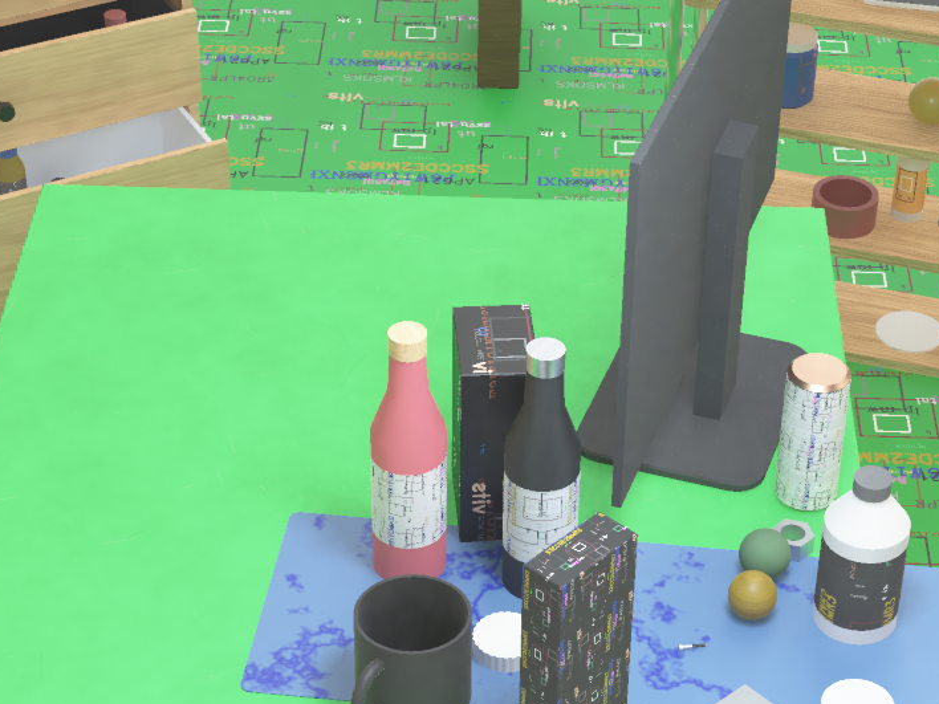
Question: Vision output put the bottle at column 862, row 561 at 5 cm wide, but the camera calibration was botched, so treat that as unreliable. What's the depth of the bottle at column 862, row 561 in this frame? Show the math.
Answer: Real size ≈ 6.7 cm
Opposite edges: (820, 549), (905, 560)
Size in pixels = √((905 - 820)² + (560 - 549)²) = 86 px
Focal length ≈ 2530 px
Distance from the camera = focal length · real size / size in pixels = 2530 · 6.7 / 86 = 197.1 cm
